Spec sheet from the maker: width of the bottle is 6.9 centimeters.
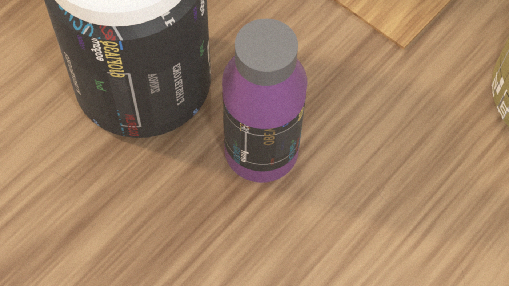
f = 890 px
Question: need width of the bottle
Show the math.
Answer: Actual size = 6.9 cm (as stated)
No estimate is needed, so the answer is 6.9 cm.
